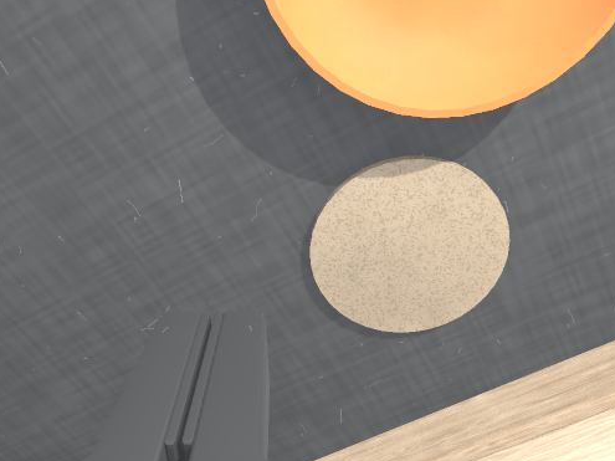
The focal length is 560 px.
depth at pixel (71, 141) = 23.6cm
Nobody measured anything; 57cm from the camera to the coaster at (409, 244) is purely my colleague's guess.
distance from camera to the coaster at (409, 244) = 25.6cm
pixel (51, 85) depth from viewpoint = 22.5cm
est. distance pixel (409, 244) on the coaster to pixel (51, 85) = 16.5cm
